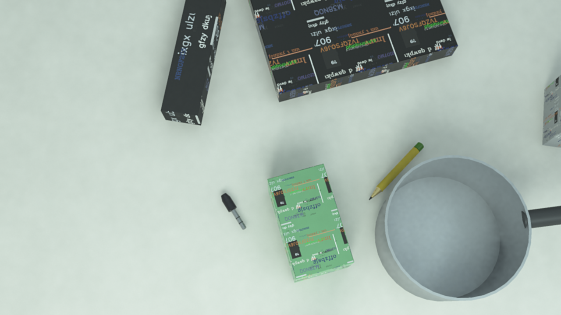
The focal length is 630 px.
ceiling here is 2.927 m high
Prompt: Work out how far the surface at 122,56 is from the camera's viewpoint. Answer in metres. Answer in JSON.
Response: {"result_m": 0.884}

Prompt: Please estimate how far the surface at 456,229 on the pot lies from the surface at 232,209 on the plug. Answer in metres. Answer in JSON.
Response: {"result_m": 0.293}

